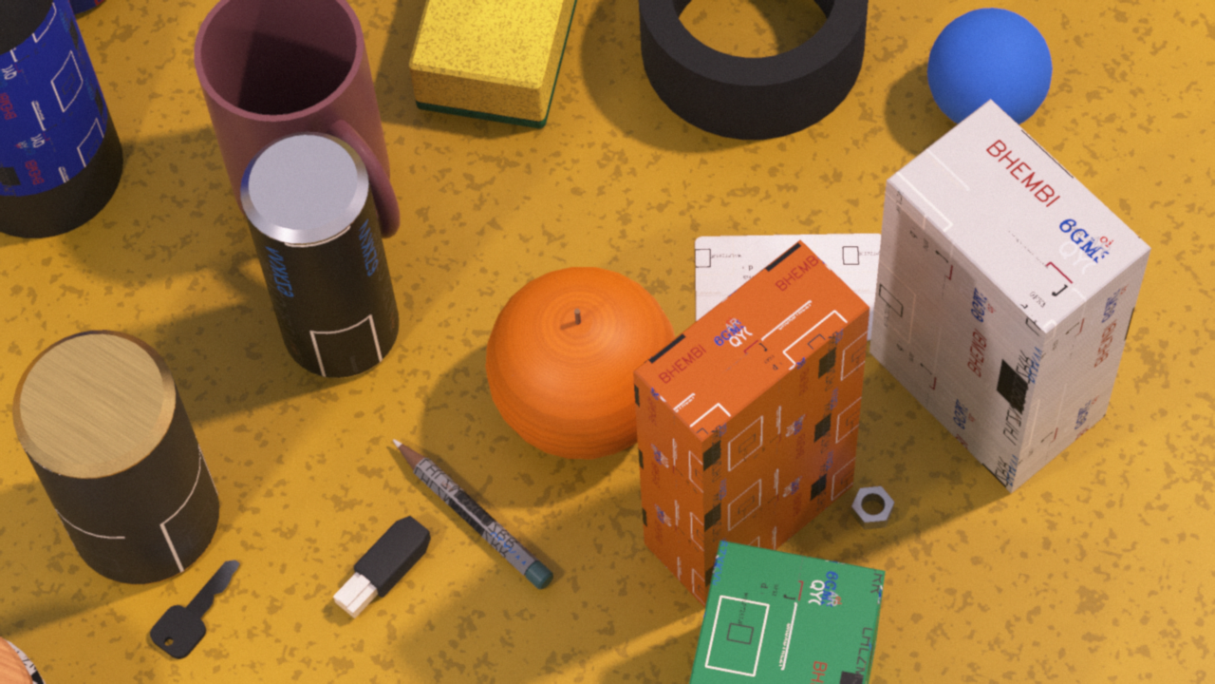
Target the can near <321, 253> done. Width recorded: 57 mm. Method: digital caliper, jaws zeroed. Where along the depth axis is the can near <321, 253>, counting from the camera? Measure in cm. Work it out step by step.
Actual size = 5.7 cm (as stated)
Edge pixels: (262, 270), (382, 240)
Size in the image = √((382 - 262)² + (270 - 240)²) = 124 px
Focal length ≈ 2890 px
Depth = focal length × actual size / size in the image = 2890 × 5.7 / 124 = 132.8 cm
